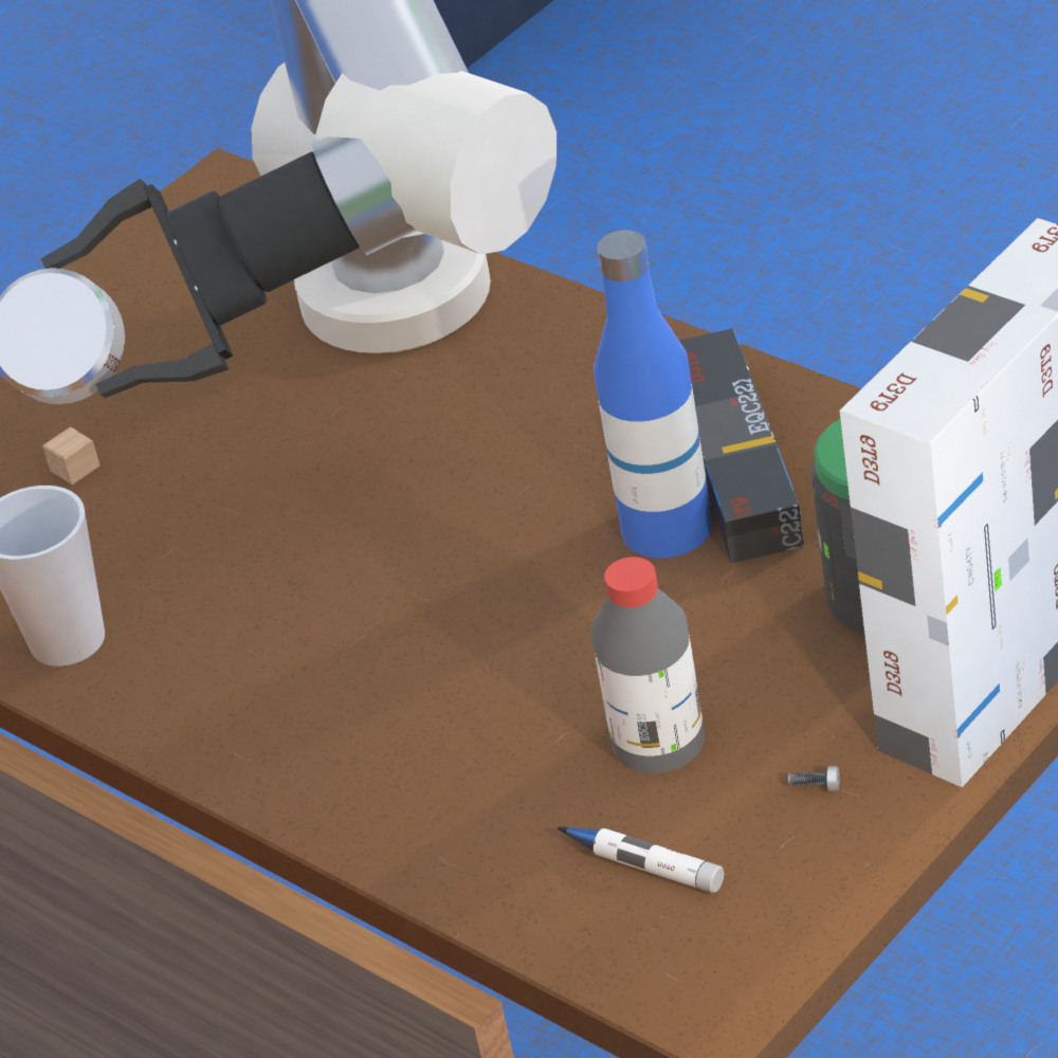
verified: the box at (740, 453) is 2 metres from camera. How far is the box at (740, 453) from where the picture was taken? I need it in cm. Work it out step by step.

Distance from the camera = 200.0 cm (from the question)
So the depth is 200.0 cm.
